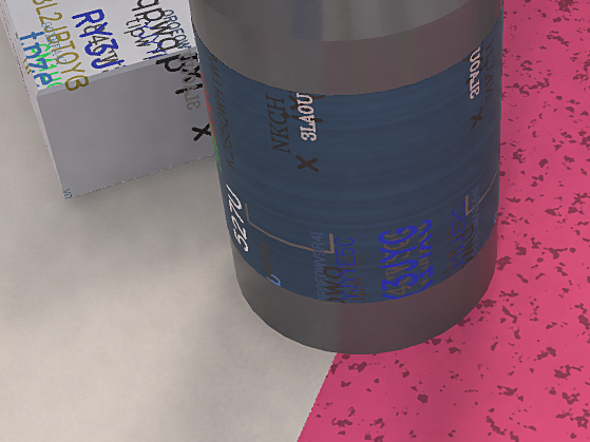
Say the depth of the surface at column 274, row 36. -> approx. 8.2 inches
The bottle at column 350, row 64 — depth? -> approx. 8.3 inches
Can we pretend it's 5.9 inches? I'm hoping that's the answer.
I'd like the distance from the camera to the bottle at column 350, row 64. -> approx. 8.3 inches
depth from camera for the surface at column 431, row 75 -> approx. 8.5 inches
